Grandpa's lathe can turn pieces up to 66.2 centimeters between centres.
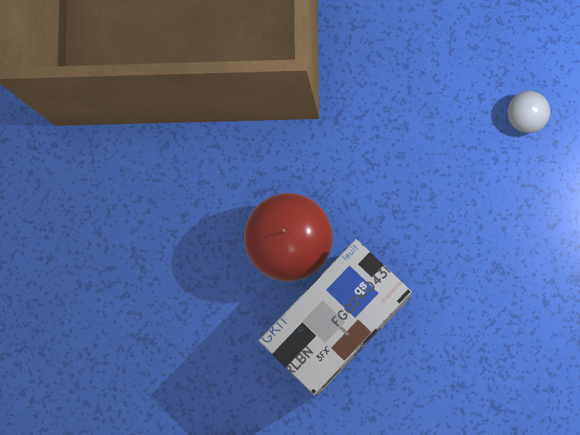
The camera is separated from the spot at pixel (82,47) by 110.5 centimeters.
